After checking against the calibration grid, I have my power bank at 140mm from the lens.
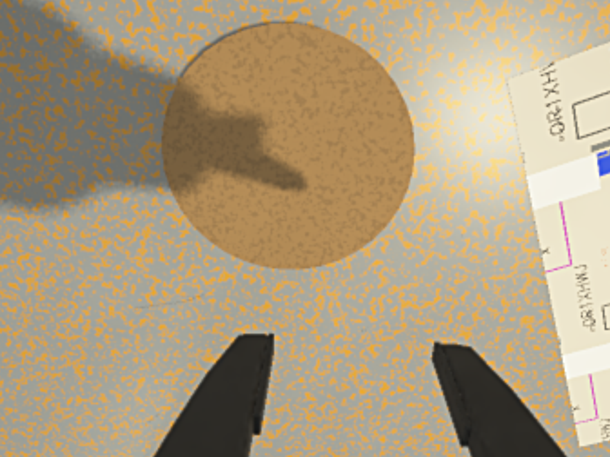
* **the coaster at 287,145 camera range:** 169mm
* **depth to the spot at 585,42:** 154mm
